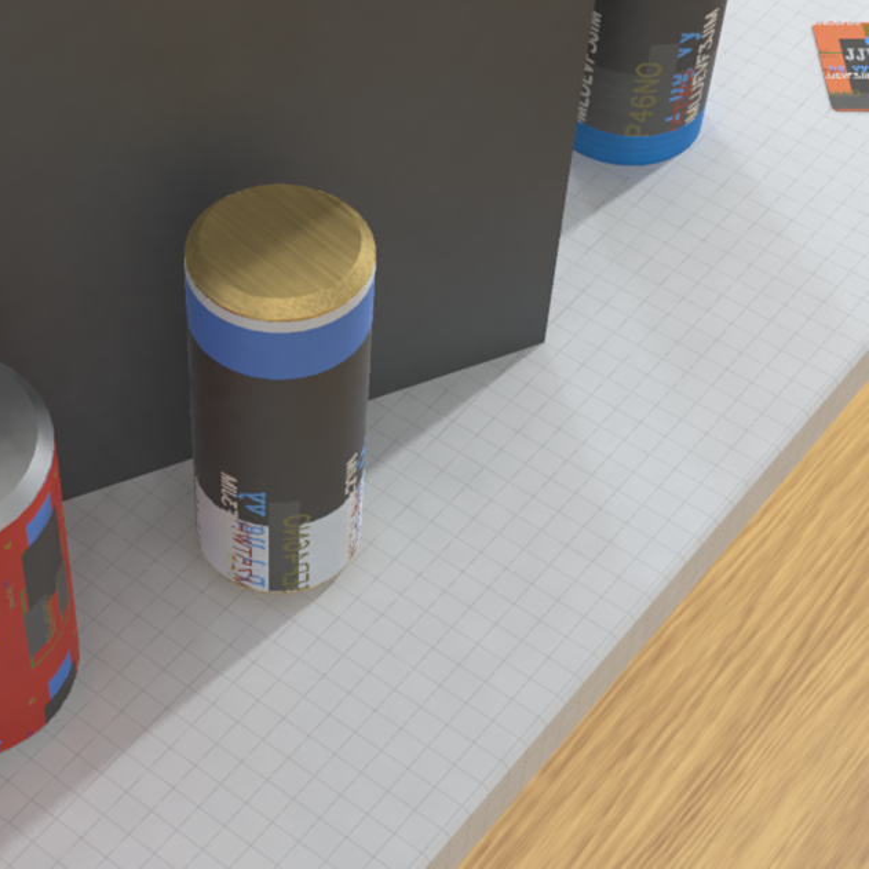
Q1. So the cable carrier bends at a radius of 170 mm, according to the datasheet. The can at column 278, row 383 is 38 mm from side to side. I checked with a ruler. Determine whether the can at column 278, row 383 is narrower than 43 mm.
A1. yes

